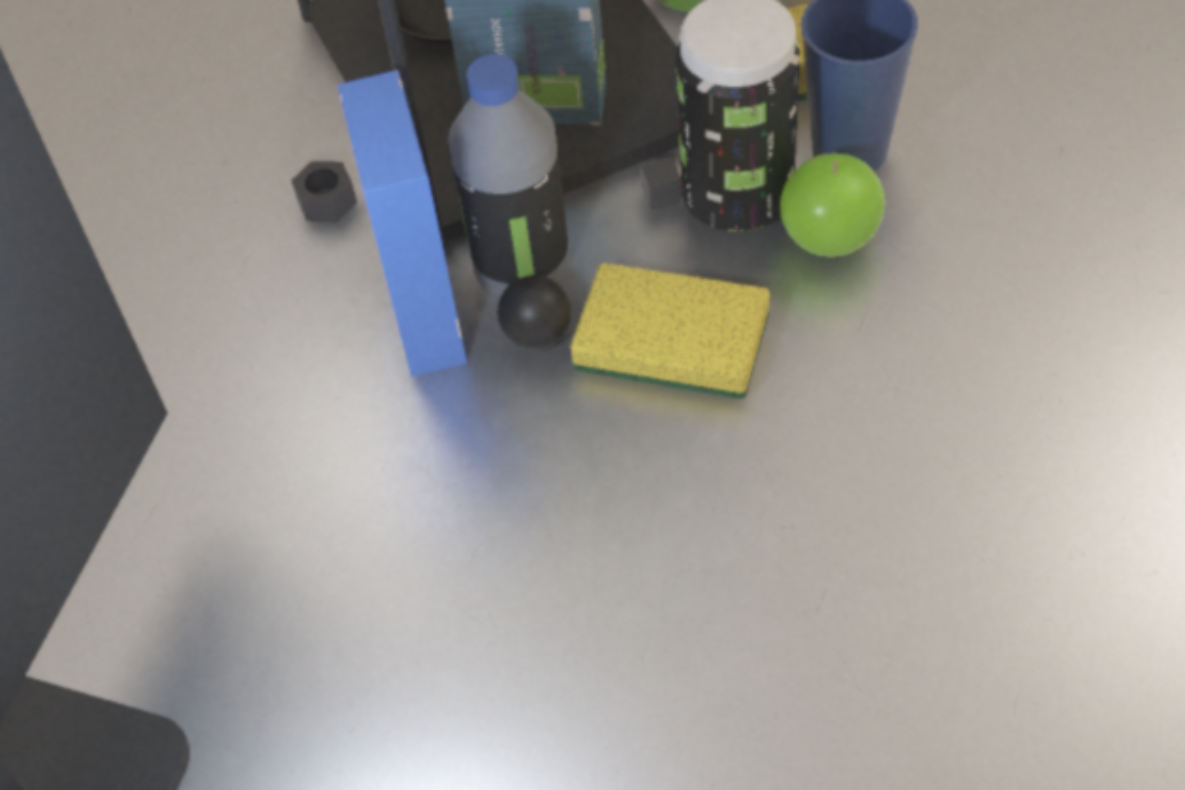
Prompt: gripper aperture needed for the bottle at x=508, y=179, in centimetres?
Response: 6.4 centimeters

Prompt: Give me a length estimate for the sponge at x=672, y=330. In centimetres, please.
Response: 11.4 centimeters

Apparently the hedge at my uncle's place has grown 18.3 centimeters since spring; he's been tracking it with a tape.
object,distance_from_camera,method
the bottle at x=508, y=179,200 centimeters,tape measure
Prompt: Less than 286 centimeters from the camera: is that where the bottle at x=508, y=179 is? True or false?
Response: True

